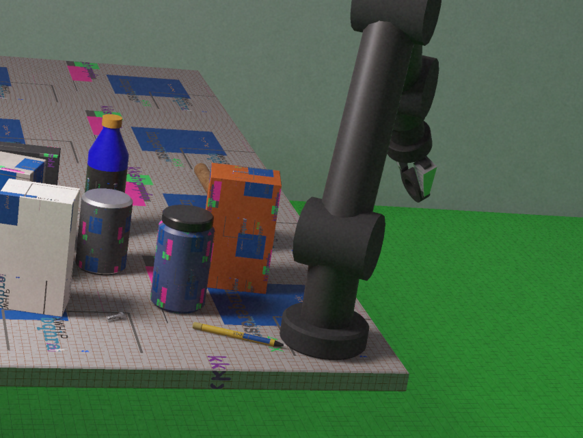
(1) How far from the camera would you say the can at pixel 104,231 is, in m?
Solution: 2.03
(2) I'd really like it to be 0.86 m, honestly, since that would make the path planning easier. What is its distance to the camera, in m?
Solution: 2.03
